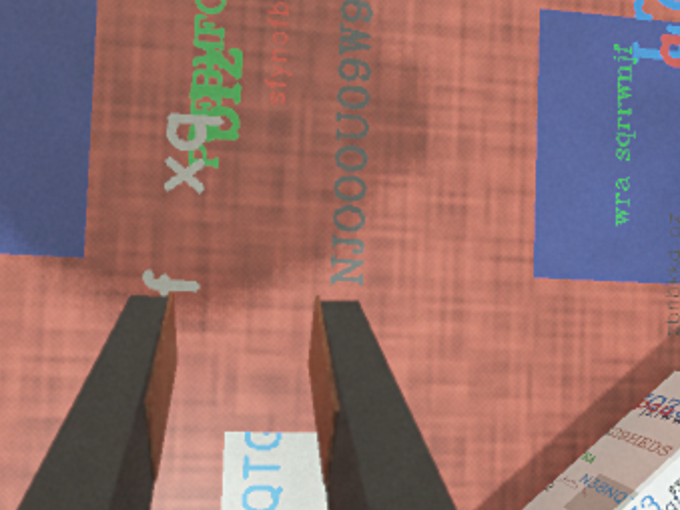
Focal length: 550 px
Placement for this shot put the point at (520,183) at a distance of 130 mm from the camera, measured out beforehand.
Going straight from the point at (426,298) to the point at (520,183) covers 33 mm.
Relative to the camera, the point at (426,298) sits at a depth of 123 mm.
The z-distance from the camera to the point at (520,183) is 130 mm.
